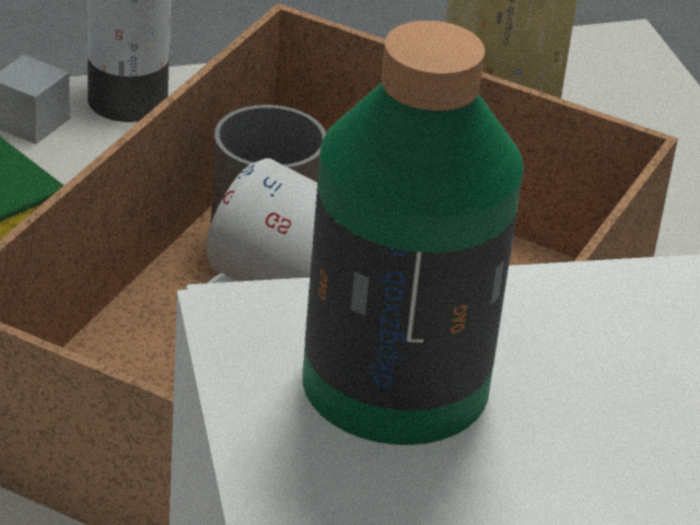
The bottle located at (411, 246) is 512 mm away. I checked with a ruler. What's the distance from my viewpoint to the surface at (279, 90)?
1212 mm.

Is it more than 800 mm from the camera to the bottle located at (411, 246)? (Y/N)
N.

